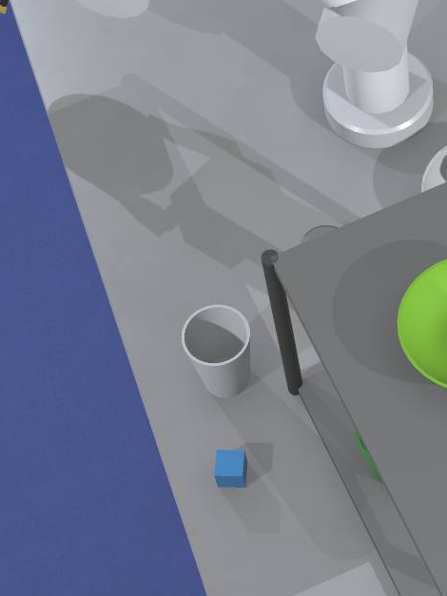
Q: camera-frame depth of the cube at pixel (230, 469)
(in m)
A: 1.88
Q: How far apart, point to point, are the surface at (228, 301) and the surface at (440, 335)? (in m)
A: 0.42
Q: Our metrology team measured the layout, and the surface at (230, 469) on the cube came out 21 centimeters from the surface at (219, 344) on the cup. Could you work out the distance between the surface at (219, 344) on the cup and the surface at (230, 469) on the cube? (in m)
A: 0.21
